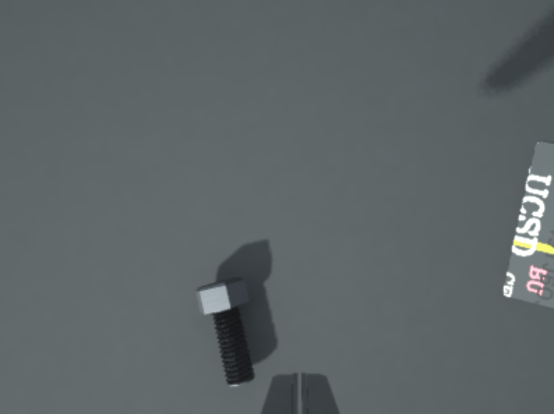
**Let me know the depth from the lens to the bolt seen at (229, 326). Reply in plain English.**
Depth: 8.4 inches.

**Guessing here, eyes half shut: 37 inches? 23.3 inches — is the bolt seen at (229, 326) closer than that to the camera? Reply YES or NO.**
YES.

